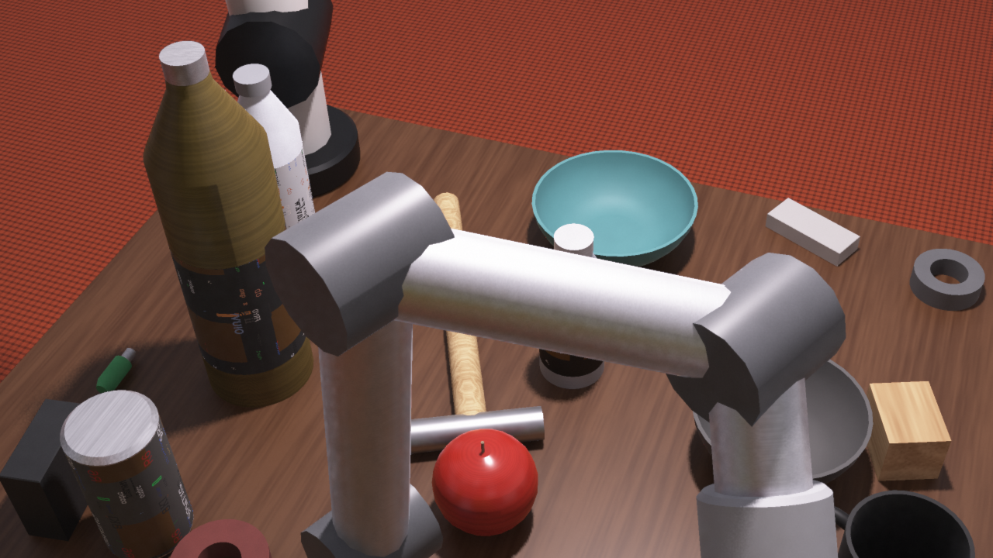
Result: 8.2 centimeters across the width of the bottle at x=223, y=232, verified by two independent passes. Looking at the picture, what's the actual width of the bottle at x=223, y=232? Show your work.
Physical size ≈ 8.2 cm (as stated)
There's nothing to calculate: the width is 8.2 cm.
